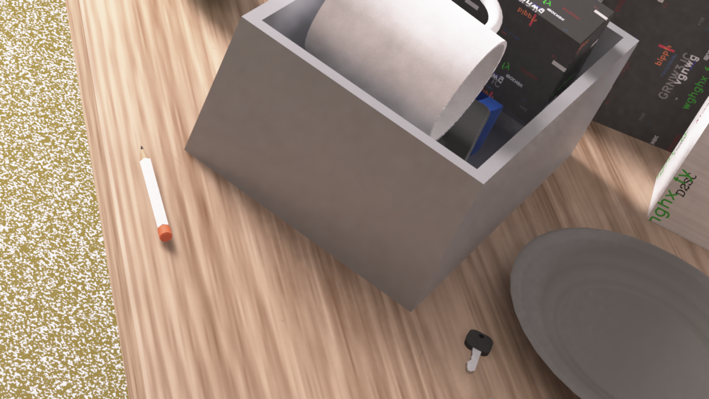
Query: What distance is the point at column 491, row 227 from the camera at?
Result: about 130.9cm
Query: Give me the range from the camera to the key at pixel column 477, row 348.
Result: about 121.3cm
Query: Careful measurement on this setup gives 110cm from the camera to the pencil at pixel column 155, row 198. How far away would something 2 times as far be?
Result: 220cm
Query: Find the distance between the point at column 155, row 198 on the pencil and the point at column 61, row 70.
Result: about 110.5cm
